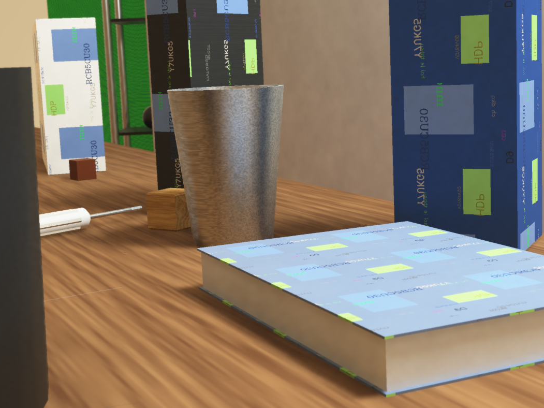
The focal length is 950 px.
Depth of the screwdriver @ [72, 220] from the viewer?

666 mm

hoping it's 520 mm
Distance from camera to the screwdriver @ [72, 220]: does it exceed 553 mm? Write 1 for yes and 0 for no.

1

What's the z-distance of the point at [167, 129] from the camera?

705 mm

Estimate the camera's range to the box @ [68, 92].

1031 mm

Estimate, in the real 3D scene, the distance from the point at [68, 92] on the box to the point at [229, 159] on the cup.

505 mm

